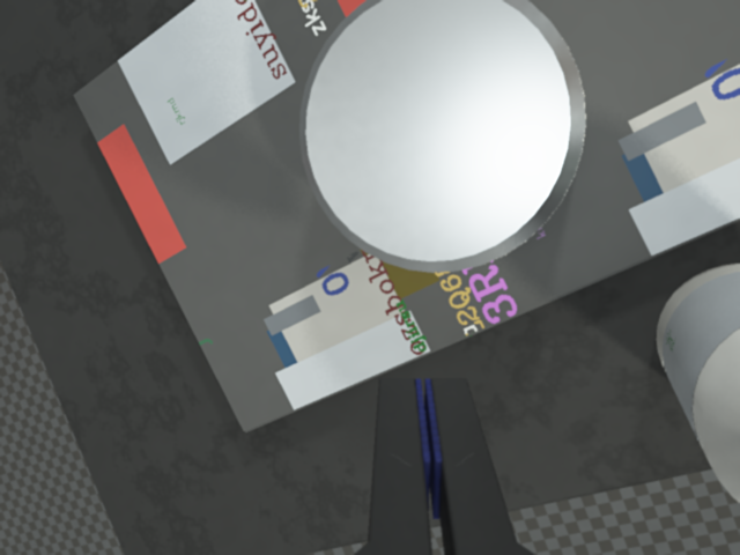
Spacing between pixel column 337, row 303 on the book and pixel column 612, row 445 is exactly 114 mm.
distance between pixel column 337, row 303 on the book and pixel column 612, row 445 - 114 mm
